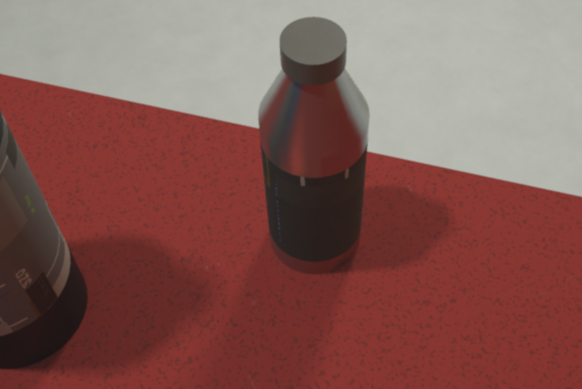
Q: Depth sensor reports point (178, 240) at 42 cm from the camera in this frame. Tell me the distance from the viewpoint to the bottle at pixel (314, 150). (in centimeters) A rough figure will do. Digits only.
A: 32
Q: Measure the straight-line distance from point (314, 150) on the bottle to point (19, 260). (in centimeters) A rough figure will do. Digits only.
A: 13
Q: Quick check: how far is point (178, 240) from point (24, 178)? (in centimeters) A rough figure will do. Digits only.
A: 12
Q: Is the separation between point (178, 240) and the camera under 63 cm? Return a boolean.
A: true
